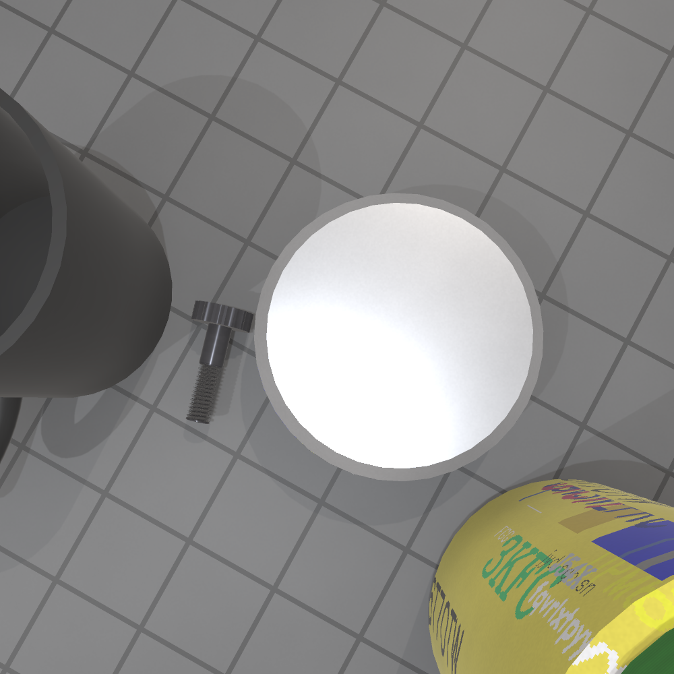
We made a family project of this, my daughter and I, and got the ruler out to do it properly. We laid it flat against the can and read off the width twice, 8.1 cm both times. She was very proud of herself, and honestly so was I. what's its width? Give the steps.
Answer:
Physical span: about 8.1 cm (given)
No estimate is needed, so the answer is 8.1 cm.
